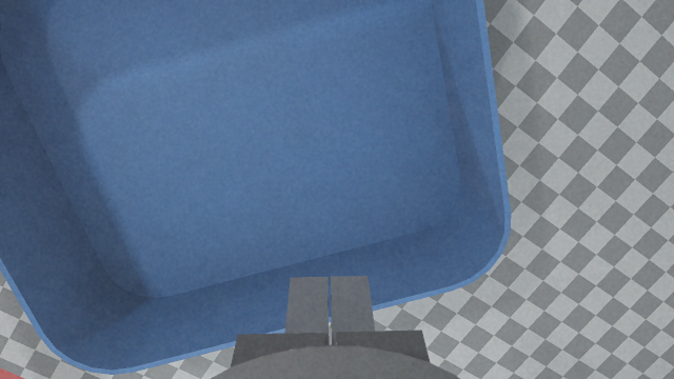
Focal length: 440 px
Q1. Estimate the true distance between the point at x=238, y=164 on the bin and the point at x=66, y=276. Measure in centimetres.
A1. 13.6 centimeters

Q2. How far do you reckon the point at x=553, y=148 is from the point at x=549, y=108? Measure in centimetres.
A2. 3.1 centimeters

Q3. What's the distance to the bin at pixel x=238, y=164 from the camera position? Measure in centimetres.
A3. 32 centimeters

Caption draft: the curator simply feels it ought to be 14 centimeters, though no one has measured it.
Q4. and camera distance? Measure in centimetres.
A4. 32 centimeters

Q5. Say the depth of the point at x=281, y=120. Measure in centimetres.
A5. 31.2 centimeters

